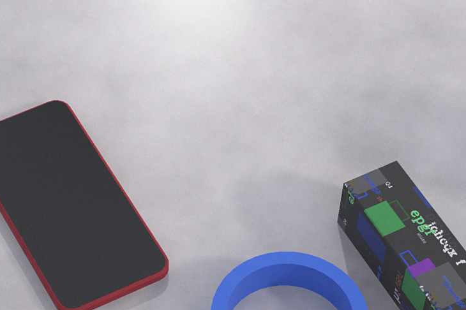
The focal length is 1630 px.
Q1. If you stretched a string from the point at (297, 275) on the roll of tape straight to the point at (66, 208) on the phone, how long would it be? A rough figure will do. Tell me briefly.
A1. About 15 cm apart.

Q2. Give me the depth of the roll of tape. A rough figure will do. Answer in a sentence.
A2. It's roughly 100 cm from the lens.

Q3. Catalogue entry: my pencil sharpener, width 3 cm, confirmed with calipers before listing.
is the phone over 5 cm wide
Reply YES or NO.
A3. YES

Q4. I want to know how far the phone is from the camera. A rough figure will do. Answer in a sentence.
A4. Its depth is about 103 cm.

